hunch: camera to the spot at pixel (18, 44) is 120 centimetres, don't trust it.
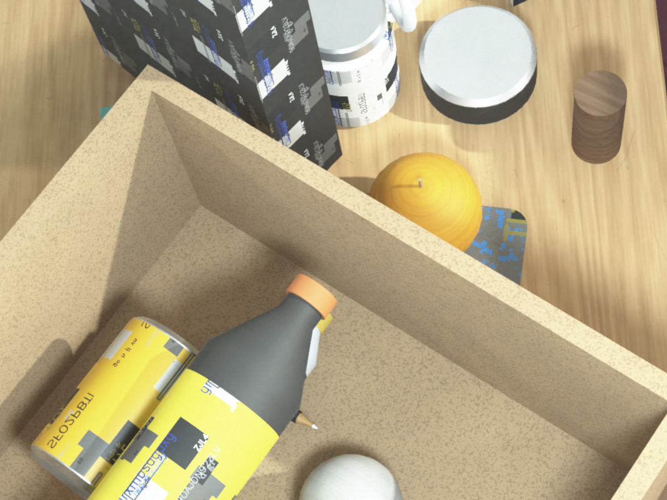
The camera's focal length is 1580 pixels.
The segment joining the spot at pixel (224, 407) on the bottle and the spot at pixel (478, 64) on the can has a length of 34.7 centimetres.
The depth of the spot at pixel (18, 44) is 121.7 centimetres.
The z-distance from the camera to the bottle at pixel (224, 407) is 92 centimetres.
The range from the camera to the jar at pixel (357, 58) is 107.1 centimetres.
